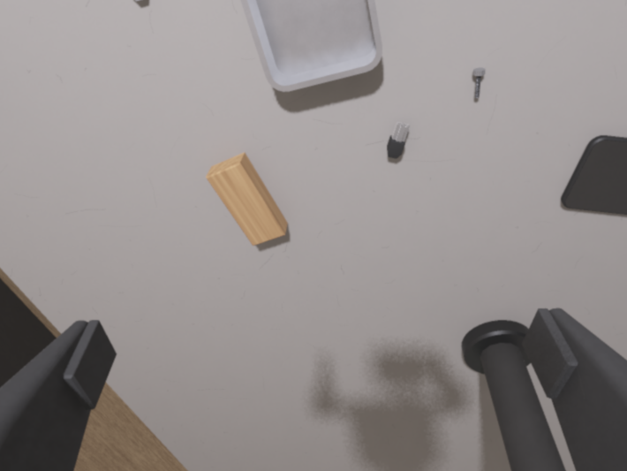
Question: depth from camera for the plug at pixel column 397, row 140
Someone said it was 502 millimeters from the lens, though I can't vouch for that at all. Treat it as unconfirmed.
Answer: 396 millimeters.

